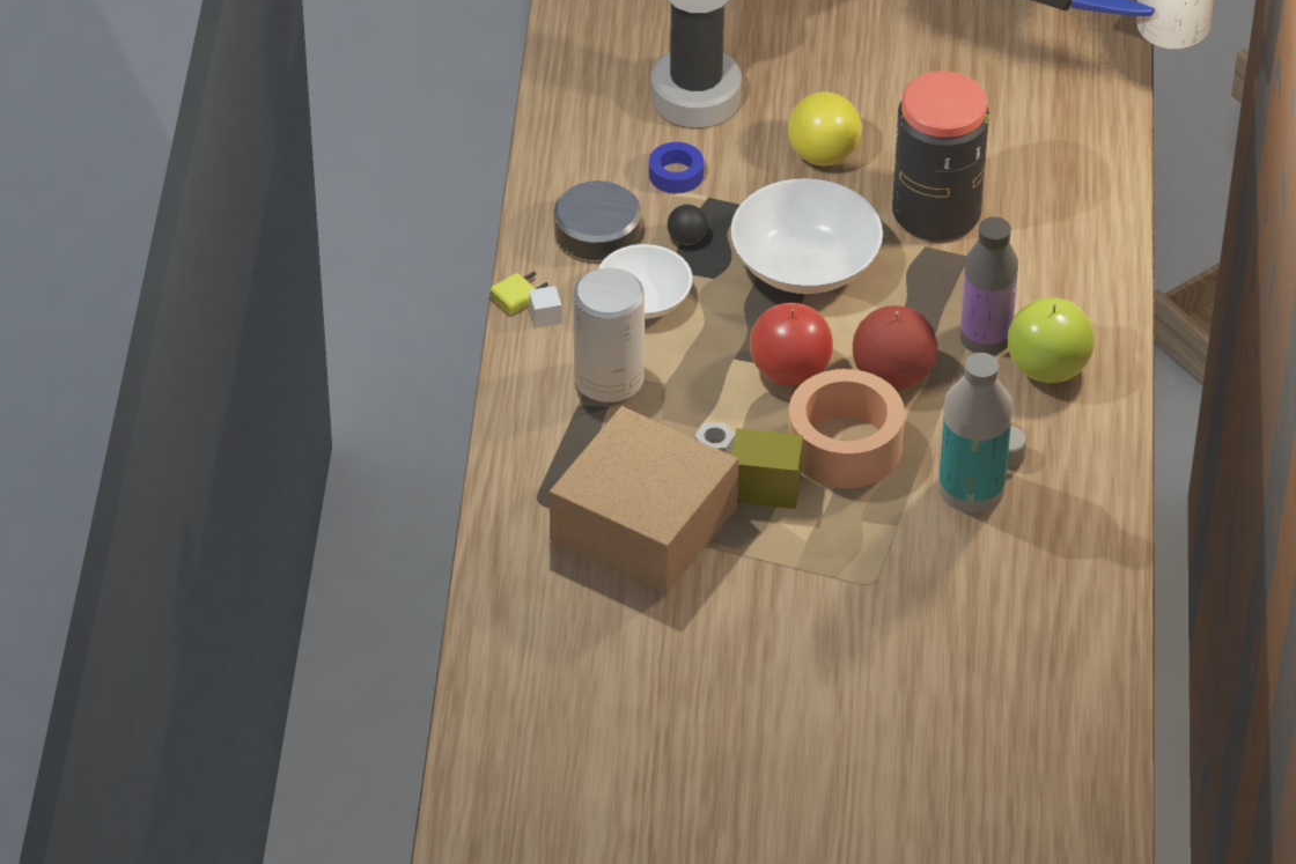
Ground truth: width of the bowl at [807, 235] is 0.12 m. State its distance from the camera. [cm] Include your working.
Physical size: about 12.0 cm, as given
Edge pixels: (731, 236), (881, 236)
Apparent size = 881 - 731 = 150 px
Focal length: about 4550 px
Distance = focal length * physical size / apparent size = 4550 * 12.0 / 150 = 364.0 cm
